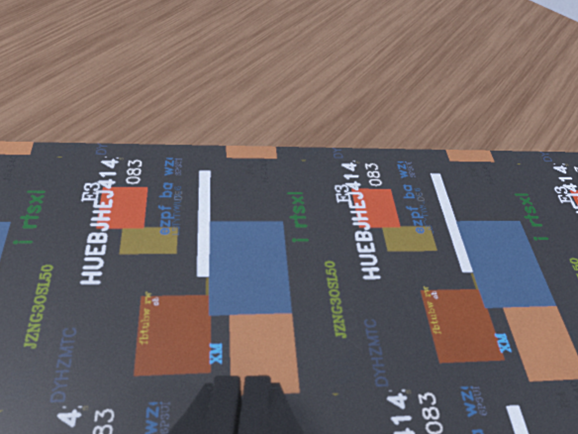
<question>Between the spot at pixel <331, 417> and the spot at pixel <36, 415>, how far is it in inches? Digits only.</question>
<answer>2.5</answer>
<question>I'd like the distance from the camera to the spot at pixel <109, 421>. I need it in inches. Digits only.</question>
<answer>4.4</answer>
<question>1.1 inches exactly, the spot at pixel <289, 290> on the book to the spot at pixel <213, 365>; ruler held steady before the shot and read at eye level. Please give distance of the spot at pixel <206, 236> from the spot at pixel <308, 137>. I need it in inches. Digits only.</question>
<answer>3.1</answer>
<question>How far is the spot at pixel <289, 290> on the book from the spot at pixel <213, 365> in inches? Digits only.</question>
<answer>1.1</answer>
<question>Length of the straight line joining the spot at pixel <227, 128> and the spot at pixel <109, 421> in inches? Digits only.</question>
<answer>4.8</answer>
